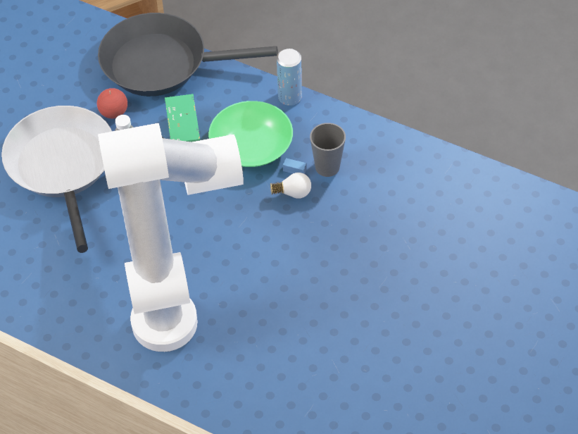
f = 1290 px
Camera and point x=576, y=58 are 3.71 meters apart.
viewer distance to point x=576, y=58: 3.71 meters.
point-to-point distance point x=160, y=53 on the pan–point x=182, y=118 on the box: 0.23 meters.
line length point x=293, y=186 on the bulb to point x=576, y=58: 1.61 meters.
